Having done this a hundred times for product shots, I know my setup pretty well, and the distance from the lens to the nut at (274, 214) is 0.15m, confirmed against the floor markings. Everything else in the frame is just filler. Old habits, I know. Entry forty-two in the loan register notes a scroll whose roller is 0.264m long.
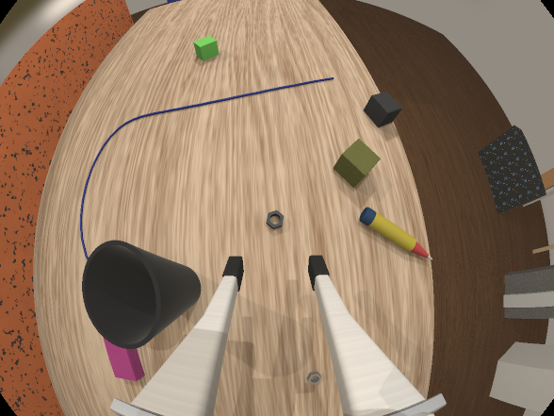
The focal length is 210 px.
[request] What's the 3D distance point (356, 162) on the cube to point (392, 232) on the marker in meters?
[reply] 0.06m
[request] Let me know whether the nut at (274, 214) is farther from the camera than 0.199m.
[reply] no
